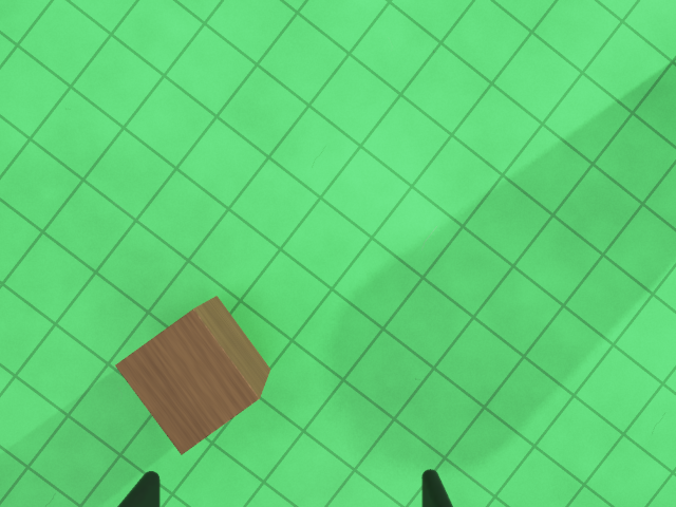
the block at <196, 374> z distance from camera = 27 cm
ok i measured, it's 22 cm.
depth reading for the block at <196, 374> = 22 cm
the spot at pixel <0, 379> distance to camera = 27 cm
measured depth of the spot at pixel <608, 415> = 27 cm
